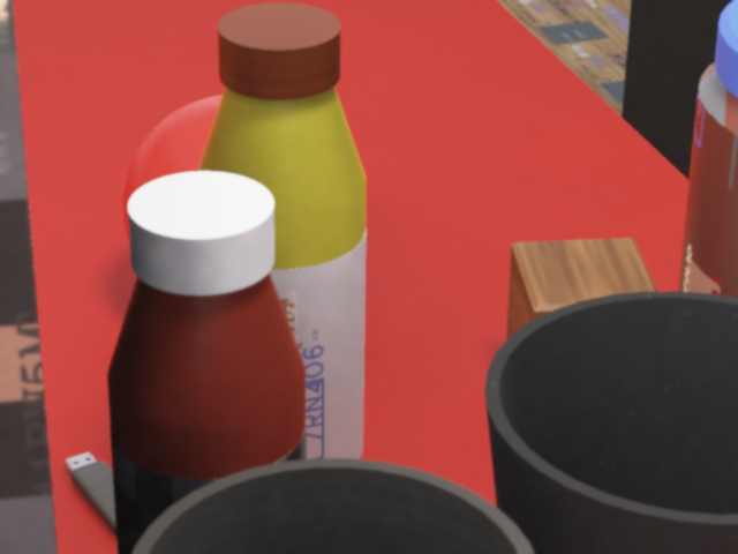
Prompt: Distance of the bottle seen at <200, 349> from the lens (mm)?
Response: 408 millimeters

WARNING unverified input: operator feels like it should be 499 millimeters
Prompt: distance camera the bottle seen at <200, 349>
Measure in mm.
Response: 408 millimeters

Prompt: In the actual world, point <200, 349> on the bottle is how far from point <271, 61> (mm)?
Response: 92 millimeters

